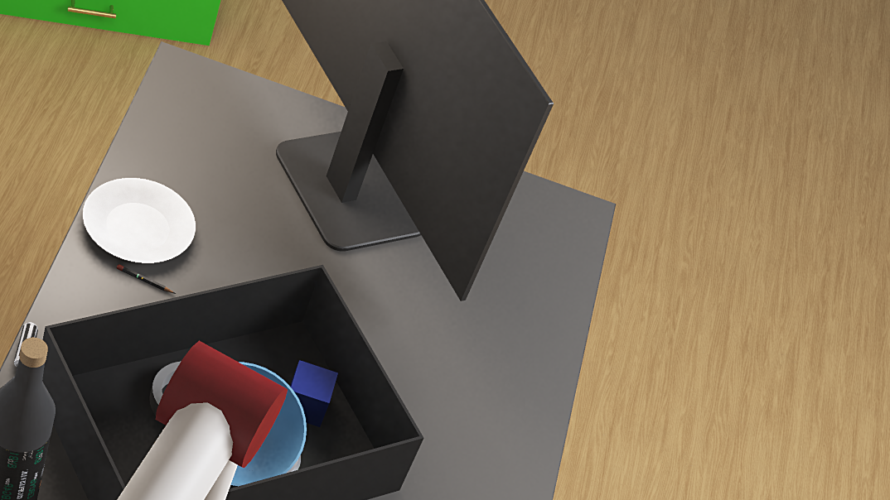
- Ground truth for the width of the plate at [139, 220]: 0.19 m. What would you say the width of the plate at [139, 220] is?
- 0.19 m
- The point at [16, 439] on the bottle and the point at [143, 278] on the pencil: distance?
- 0.57 m
